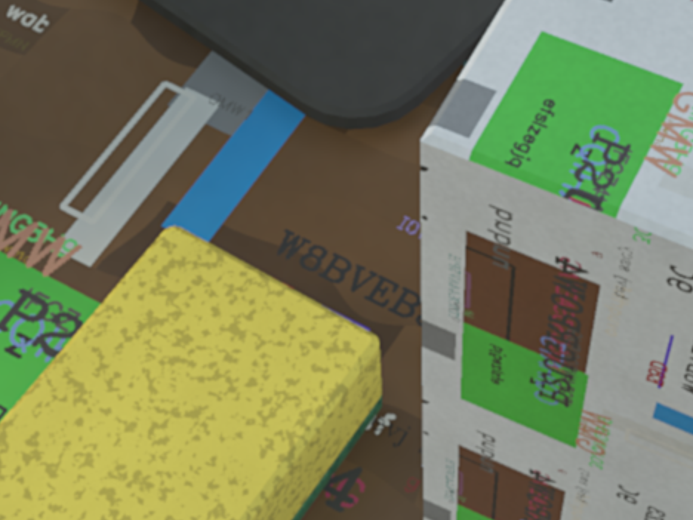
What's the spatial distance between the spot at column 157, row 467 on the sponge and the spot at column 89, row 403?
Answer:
26 mm
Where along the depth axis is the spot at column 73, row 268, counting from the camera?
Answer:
498 mm
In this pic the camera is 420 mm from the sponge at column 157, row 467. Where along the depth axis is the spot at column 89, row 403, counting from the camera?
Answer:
431 mm
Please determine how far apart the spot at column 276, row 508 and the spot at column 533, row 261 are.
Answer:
266 mm
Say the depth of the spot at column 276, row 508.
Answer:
427 mm
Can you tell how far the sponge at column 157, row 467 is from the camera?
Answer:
420 mm
